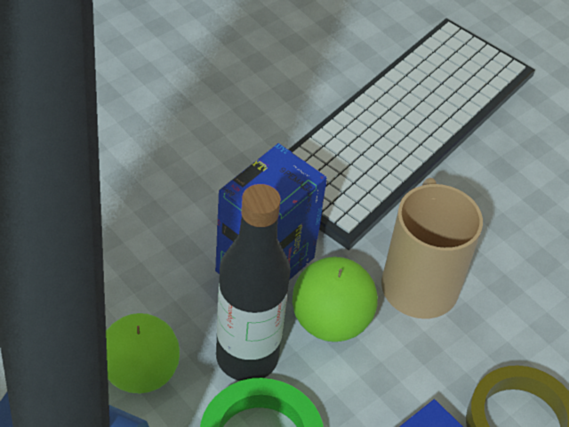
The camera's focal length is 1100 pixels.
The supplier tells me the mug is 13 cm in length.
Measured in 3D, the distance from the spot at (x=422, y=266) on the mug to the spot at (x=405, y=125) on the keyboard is 24 cm.
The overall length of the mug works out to 13 cm.
